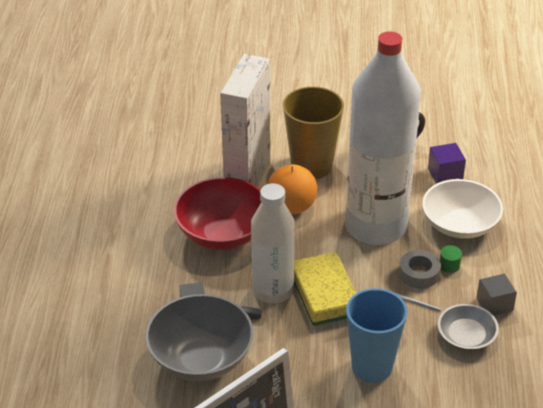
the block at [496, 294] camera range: 5 feet.
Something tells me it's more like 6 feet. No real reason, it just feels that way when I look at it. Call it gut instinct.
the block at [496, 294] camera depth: 5 feet.
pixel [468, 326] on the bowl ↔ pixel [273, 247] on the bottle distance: 1 foot.
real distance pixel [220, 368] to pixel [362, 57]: 2 feet.
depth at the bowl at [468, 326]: 5 feet.
